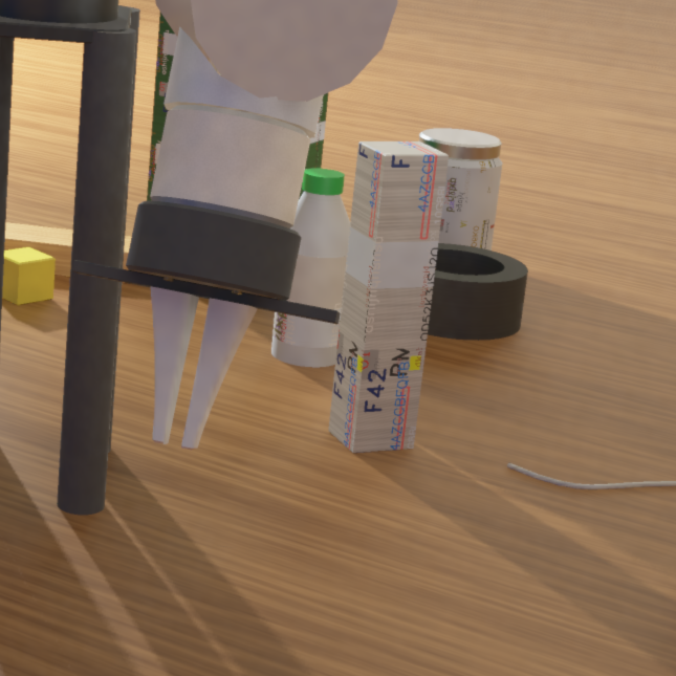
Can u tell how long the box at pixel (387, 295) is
20.1cm or so.
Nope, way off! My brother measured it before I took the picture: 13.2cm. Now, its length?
No need to estimate: it's 13.2cm.
